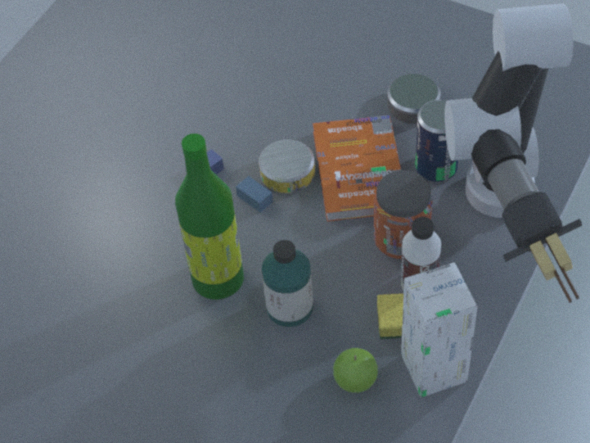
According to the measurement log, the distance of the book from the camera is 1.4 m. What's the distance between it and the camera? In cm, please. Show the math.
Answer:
Distance ≈ 140.0 cm (your figure)
There's nothing to calculate: the depth is 140.0 cm.
